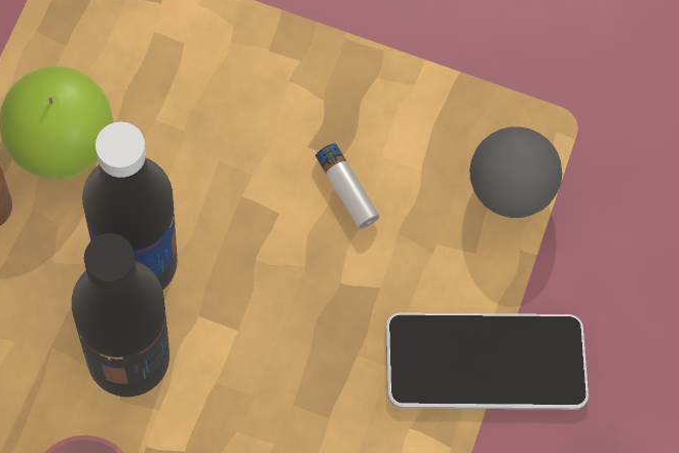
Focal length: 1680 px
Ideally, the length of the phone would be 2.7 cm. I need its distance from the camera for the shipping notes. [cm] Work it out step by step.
Real size ≈ 14.2 cm
Edge pixels: (386, 361), (585, 361)
Size in the image = 585 − 386 = 199 px
Distance from the camera = focal length × real size / size in the image = 1680 × 14.2 / 199 = 119.9 cm
